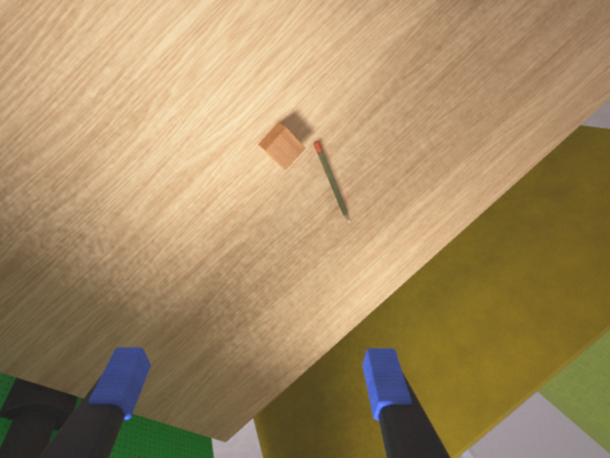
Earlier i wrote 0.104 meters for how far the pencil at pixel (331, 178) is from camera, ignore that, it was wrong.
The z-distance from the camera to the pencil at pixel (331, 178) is 0.435 meters.
